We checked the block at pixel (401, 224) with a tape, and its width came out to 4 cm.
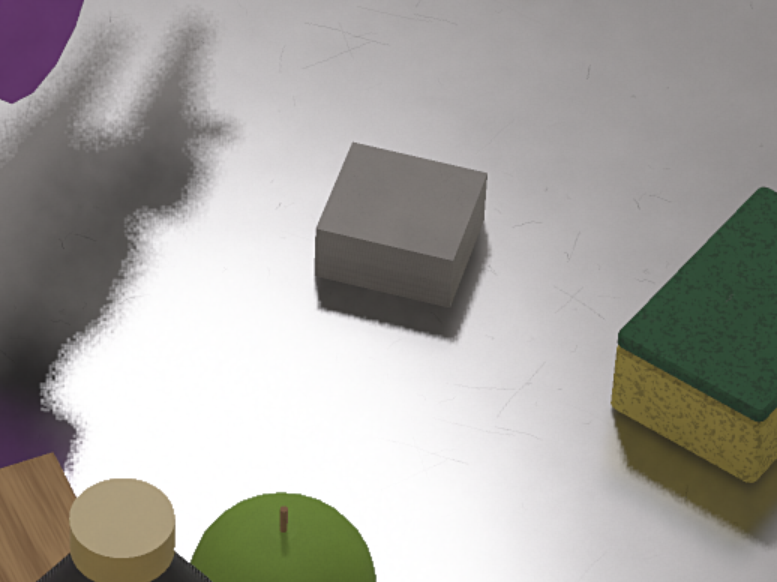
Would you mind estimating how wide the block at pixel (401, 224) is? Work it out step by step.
Physical size ≈ 4.0 cm (your figure)
Answer: 4.0 cm
